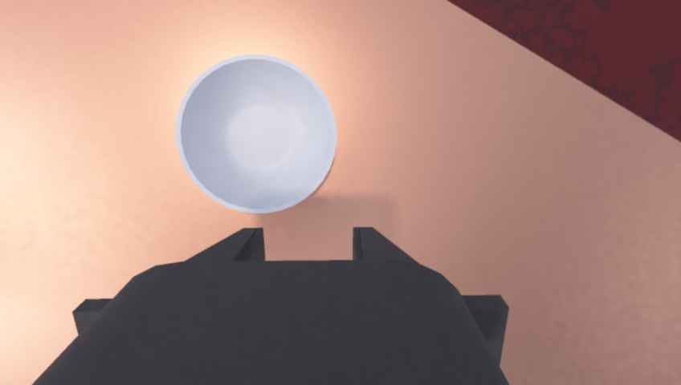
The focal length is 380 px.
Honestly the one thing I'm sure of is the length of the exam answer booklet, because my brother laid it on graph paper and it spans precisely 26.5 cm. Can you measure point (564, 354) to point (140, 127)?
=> 38.9 cm
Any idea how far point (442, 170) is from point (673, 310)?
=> 25.9 cm
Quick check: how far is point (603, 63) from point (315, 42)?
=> 115.1 cm
